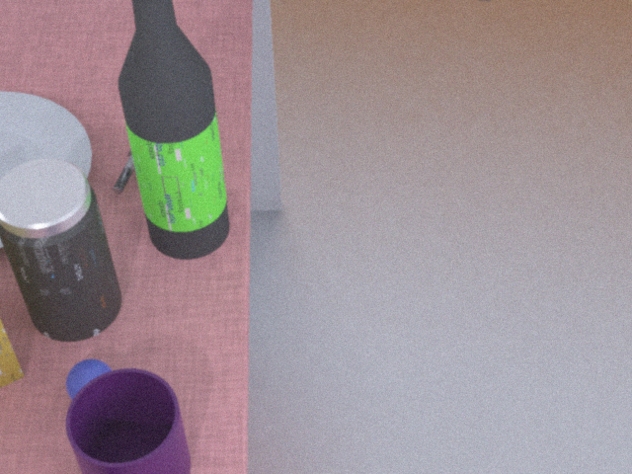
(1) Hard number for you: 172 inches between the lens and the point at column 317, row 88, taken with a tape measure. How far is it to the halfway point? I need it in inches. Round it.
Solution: 86 inches
